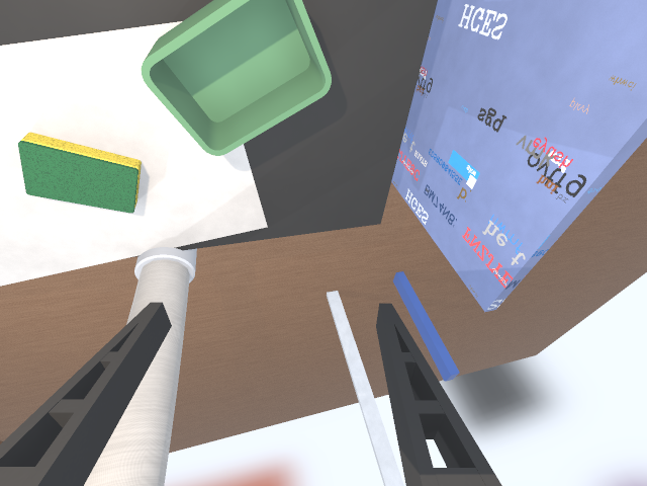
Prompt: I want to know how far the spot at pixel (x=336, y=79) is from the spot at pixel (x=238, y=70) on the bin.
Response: 115 millimetres

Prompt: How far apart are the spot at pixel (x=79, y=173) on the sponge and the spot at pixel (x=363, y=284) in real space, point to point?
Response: 1879 millimetres

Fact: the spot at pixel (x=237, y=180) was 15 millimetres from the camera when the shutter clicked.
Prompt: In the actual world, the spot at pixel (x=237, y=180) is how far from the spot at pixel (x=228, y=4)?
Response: 220 millimetres

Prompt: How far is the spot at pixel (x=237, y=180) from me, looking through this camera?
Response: That 15 millimetres doesn't fit this picture. I'd estimate 418 millimetres.

